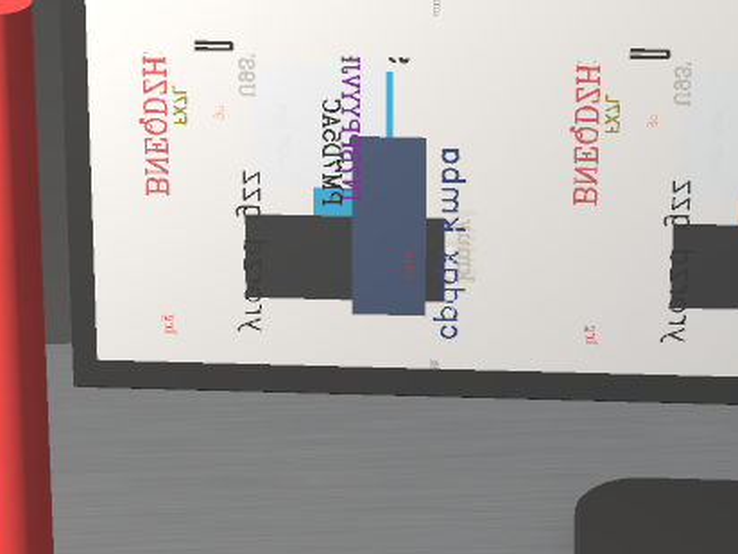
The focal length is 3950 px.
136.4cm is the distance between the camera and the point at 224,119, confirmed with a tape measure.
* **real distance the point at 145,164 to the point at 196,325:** 6.4cm
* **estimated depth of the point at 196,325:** 139.9cm
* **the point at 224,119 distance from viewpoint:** 136.4cm
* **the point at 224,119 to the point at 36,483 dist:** 23.2cm
